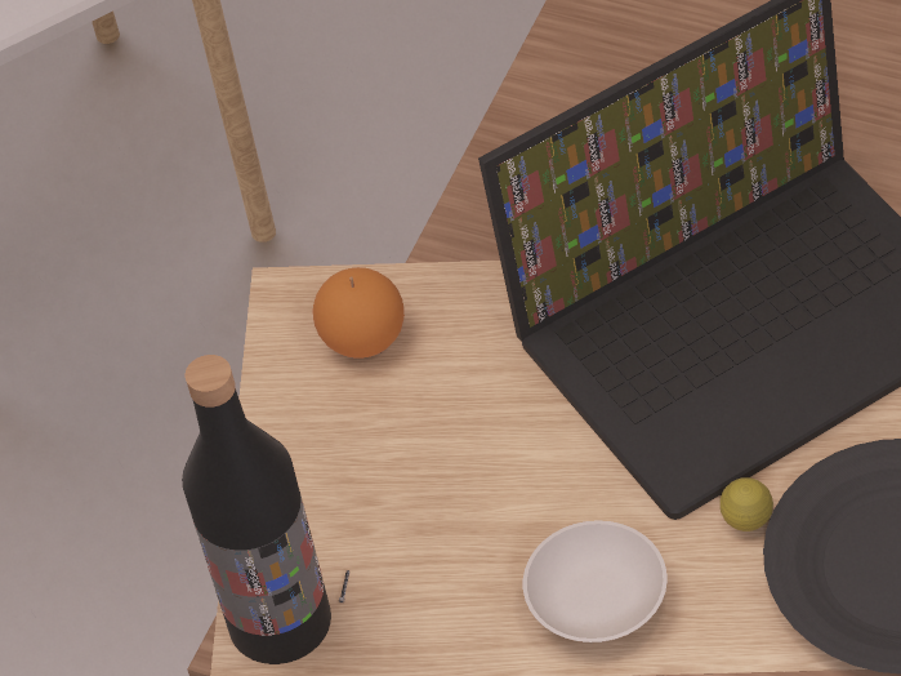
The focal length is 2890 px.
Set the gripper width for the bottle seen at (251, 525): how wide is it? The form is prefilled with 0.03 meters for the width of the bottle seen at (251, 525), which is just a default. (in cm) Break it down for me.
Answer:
Depth ≈ 197.4 cm
Edges: (195, 525), (300, 492)
Size in the image = √((300 - 195)² + (525 - 492)²) = 110 px
True size = depth × size in the image / focal length = 197.4 × 110 / 2890 = 7.5 cm
